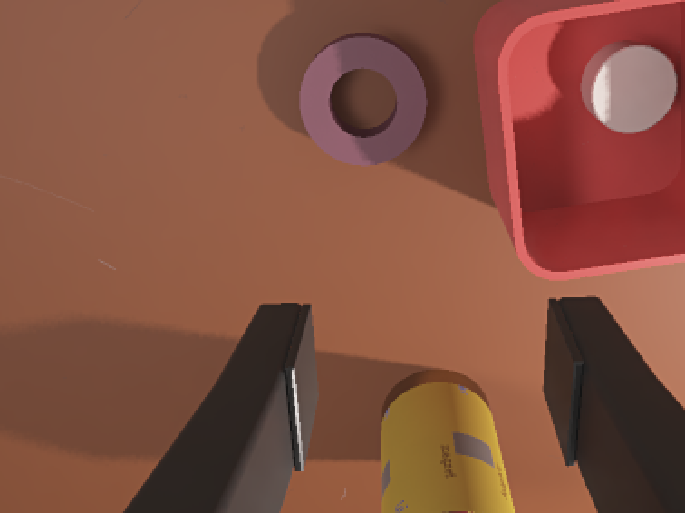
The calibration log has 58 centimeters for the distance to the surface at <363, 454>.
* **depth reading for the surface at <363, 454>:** 58 centimeters.
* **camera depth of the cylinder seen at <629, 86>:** 44 centimeters.
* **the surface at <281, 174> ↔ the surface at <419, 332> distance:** 14.5 centimeters.
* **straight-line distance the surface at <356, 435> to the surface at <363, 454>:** 1.7 centimeters.
